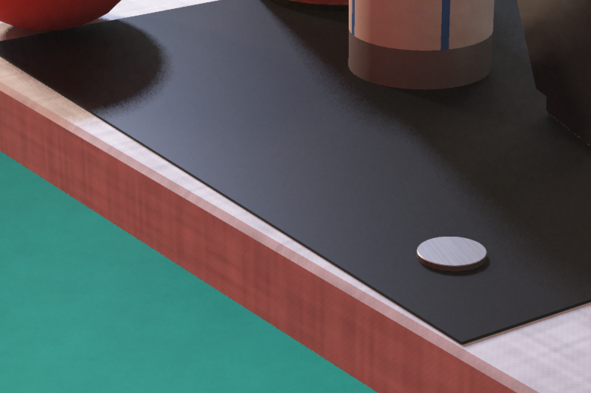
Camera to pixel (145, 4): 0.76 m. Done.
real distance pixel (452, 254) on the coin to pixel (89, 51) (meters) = 0.23
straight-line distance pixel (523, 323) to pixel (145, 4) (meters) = 0.33
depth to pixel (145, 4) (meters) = 0.76
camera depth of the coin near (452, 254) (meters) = 0.52
